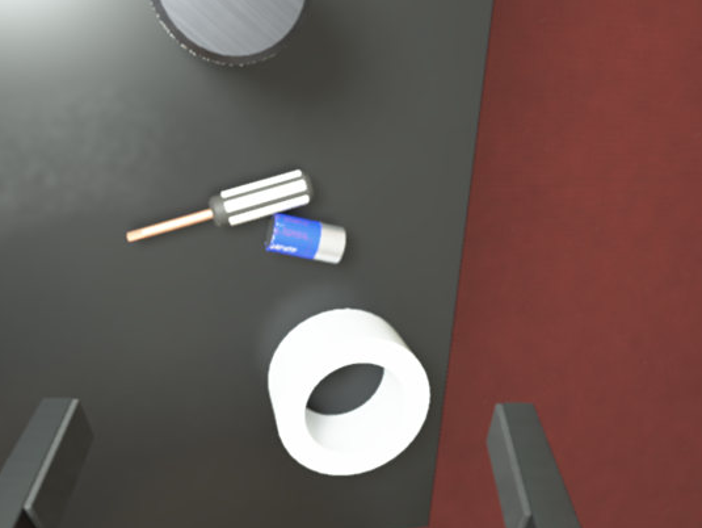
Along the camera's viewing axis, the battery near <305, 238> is 39 cm out.
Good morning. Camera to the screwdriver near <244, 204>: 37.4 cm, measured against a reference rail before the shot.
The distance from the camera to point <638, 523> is 159 cm.
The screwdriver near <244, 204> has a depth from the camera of 37.4 cm.
